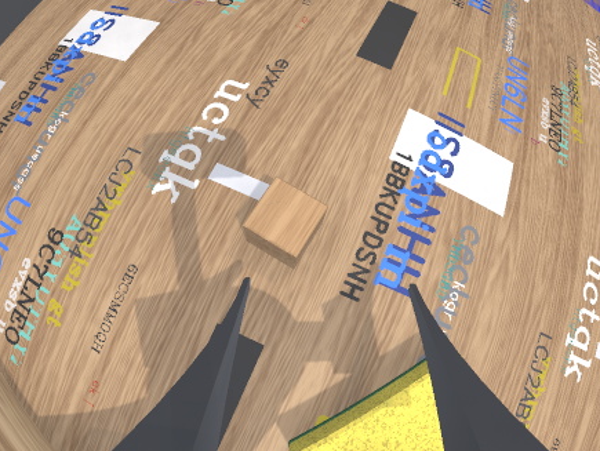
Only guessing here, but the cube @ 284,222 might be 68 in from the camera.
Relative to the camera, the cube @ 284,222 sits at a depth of 7.5 in.
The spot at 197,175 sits 9.1 in from the camera.
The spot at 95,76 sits 10.1 in from the camera.
